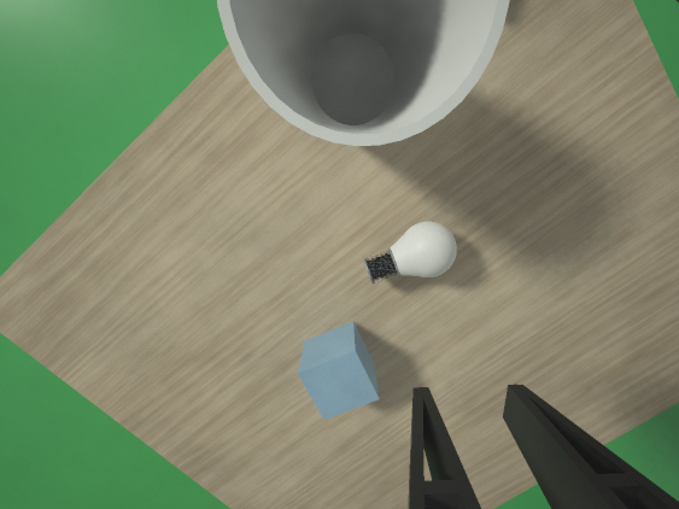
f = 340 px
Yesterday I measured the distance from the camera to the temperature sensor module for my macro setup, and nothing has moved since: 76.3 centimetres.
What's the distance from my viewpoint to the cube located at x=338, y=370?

19.4 centimetres

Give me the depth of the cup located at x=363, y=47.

17.9 centimetres

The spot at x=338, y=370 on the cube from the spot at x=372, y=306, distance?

4.8 centimetres

